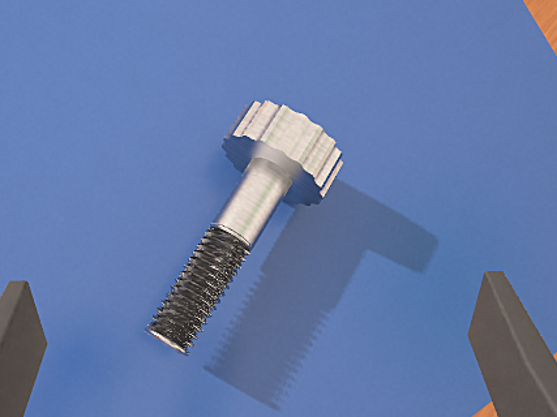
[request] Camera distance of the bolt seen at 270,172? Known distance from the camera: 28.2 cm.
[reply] 28.2 cm
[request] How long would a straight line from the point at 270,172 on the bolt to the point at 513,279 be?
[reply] Around 15.7 cm
